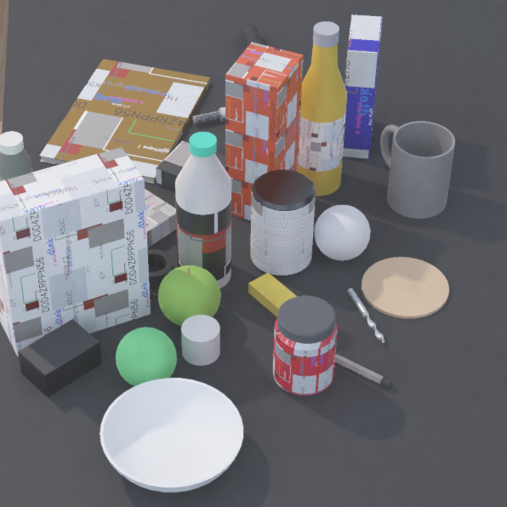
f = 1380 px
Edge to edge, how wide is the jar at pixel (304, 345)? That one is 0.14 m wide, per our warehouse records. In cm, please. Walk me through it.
Physical size = 14.0 cm (given)
No estimate is needed, so the answer is 14.0 cm.
